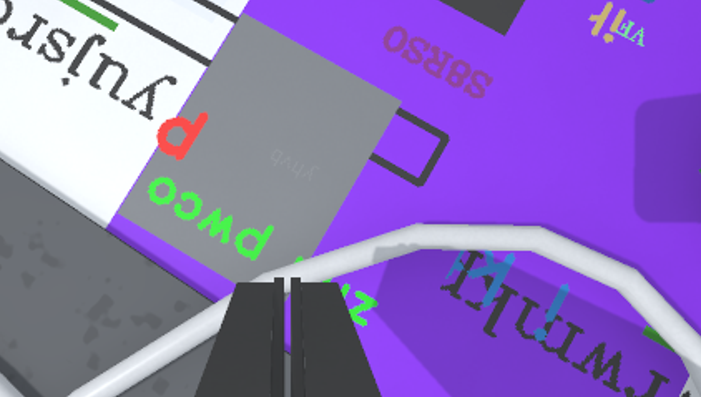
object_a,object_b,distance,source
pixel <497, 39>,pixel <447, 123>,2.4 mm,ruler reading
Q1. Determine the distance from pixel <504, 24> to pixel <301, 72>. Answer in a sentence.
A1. That's roughly 4.9 centimetres.

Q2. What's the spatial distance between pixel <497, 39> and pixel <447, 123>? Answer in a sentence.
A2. That 2.4 mm doesn't fit this picture. I'd estimate 2.4 centimetres.

